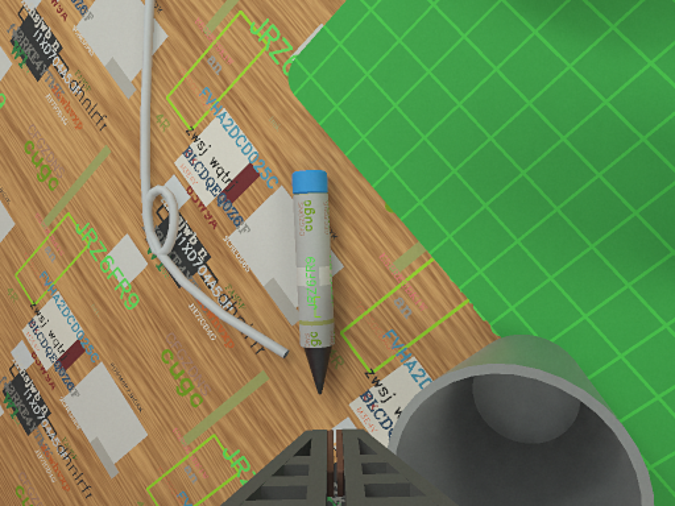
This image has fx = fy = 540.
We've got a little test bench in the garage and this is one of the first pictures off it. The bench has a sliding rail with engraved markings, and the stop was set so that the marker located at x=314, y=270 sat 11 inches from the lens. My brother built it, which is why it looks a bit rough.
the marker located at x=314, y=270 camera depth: 11 inches
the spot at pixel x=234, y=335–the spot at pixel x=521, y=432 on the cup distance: 6.5 inches
